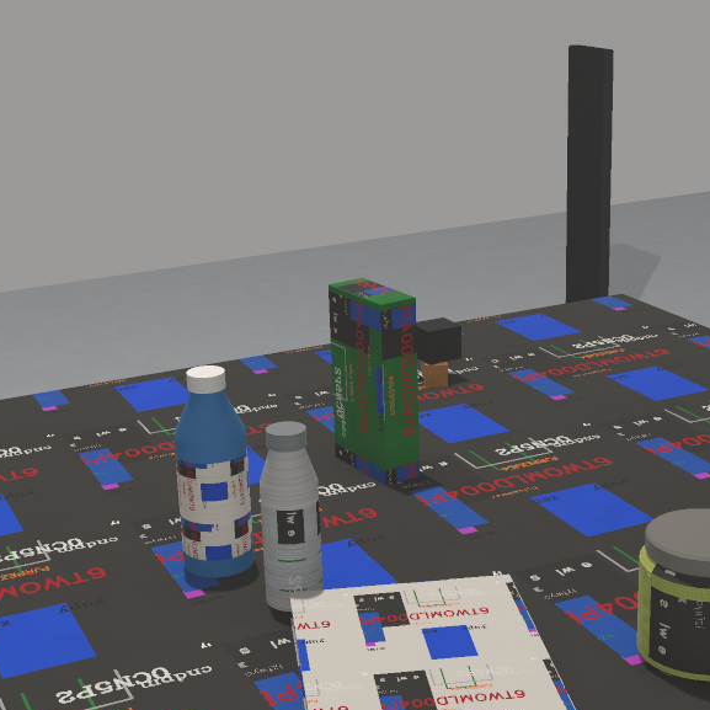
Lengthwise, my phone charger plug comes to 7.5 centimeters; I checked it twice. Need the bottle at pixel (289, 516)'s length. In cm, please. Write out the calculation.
Depth ≈ 107.7 cm
Edges: (285, 422), (294, 591)
Size in the image = √((294 - 285)² + (591 - 422)²) = 169 px
Focal length ≈ 1450 px
Actual size = depth · size in the image / focal length = 107.7 · 169 / 1450 = 12.6 cm
